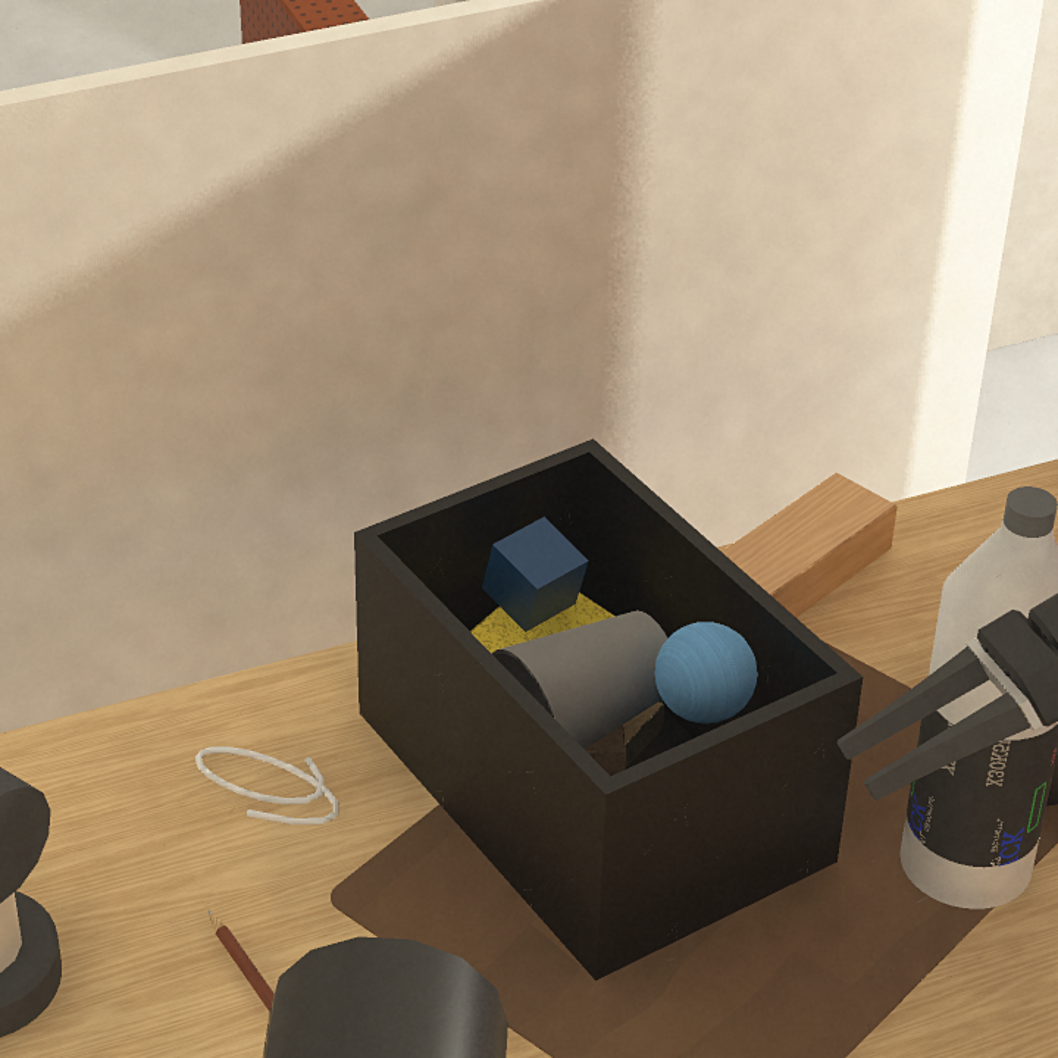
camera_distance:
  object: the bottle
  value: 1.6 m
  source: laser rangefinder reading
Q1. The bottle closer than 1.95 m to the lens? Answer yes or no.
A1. yes

